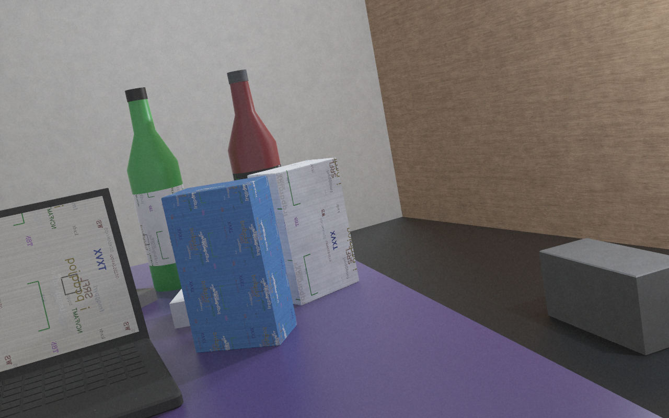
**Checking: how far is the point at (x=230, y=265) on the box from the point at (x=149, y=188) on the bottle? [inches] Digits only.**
14.3

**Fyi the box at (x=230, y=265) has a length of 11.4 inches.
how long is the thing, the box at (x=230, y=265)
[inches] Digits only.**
11.4

